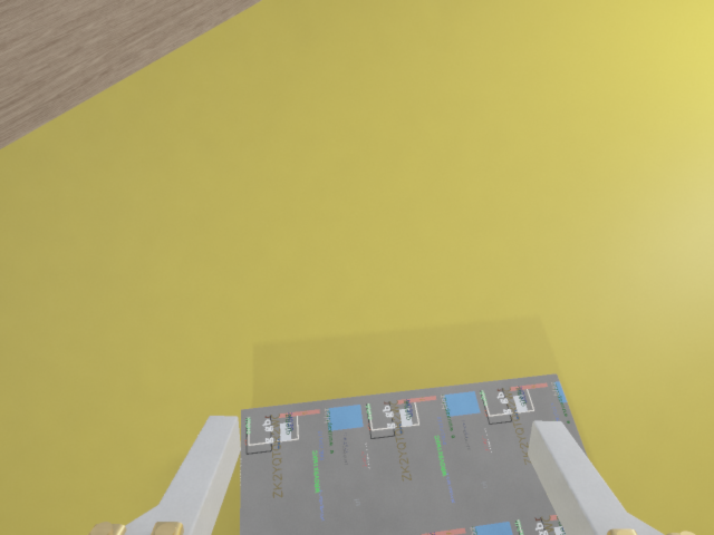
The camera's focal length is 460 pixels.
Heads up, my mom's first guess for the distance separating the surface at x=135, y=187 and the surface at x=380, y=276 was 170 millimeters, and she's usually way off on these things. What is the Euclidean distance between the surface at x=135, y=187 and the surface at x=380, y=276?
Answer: 248 millimeters.
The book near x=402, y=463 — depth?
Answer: 289 millimeters.
